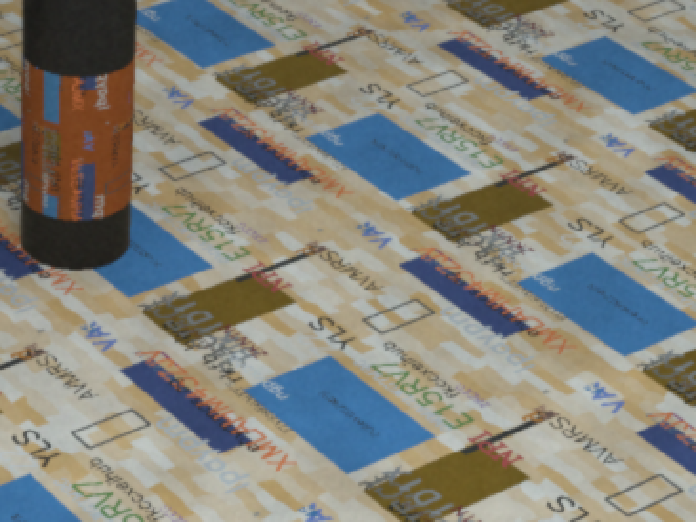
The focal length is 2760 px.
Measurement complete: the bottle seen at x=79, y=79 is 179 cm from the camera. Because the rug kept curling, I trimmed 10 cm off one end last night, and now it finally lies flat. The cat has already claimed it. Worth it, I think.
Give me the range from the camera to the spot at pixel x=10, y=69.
210 cm
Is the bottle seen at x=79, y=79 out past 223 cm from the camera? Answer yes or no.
no
